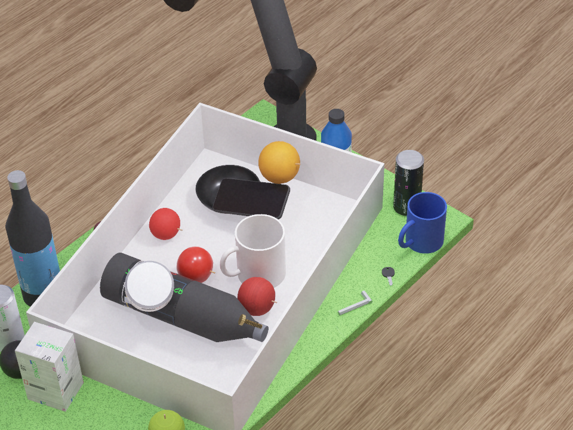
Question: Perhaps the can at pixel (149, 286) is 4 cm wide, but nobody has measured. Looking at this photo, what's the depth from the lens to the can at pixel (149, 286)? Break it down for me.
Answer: True size ~ 8.4 cm
Opposite edges: (125, 286), (173, 286)
Size in pixels = 173 - 125 = 48 px
Focal length ~ 1340 px
Depth = focal length * true size / size in pixels = 1340 * 8.4 / 48 = 234.5 cm
